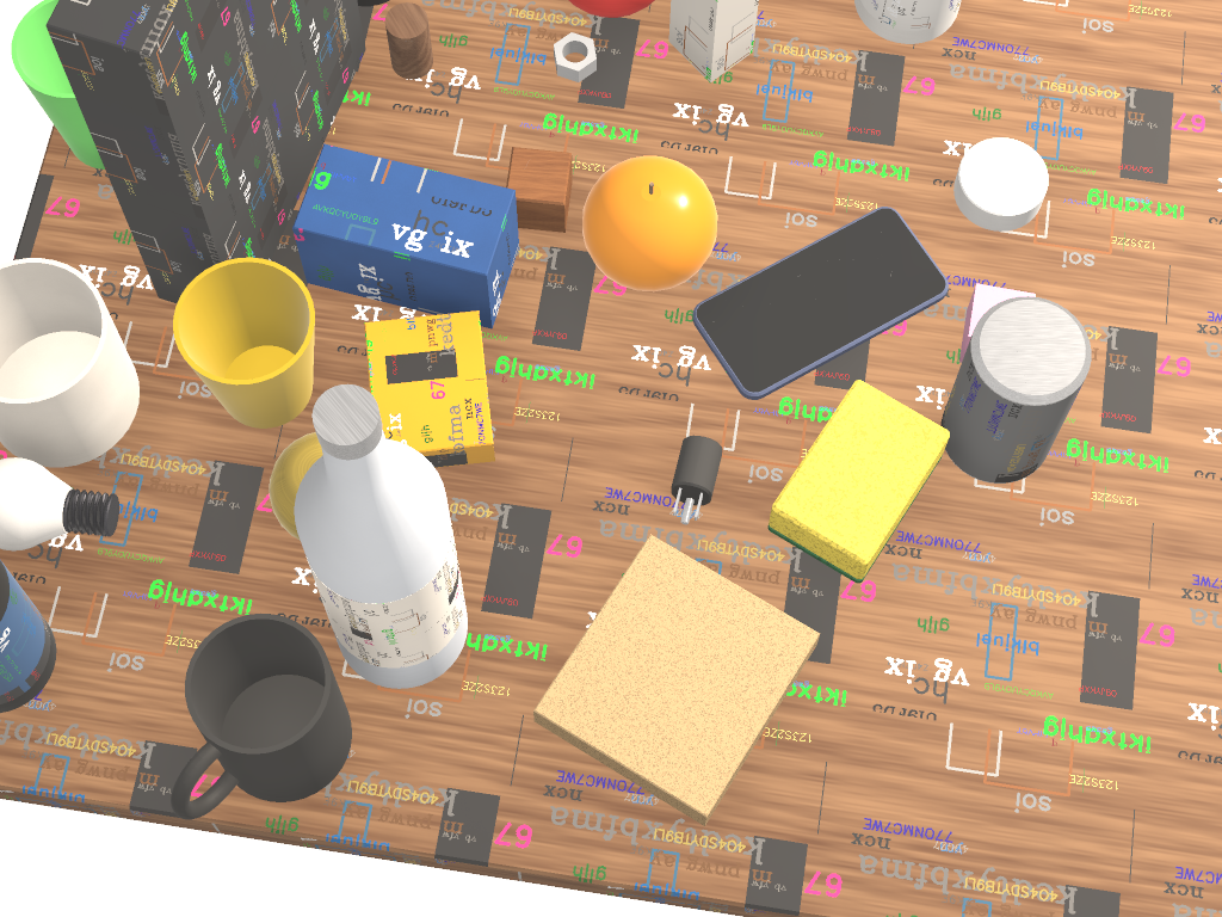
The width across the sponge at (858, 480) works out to 0.2ft.
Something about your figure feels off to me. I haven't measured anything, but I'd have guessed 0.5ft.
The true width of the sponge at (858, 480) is 0.2ft.
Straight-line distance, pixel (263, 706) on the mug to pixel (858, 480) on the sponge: 1.2ft.
